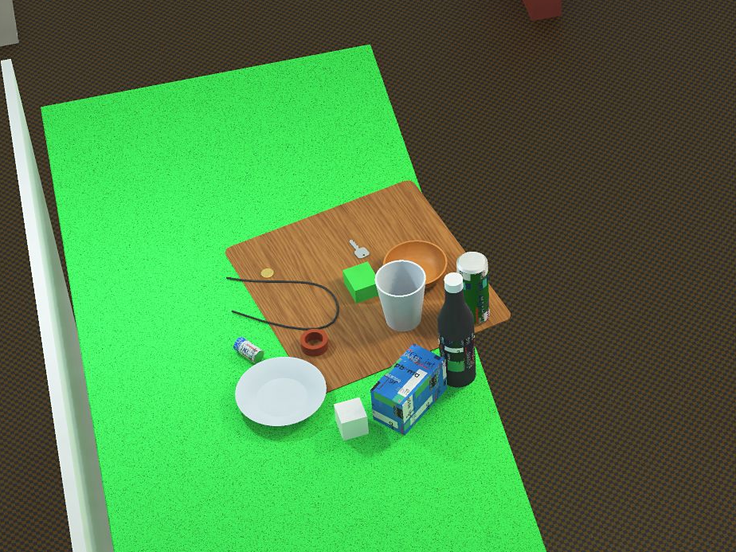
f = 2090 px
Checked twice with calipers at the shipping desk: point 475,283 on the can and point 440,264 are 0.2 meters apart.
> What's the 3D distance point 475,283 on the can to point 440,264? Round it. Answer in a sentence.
It comes to 0.2 meters.
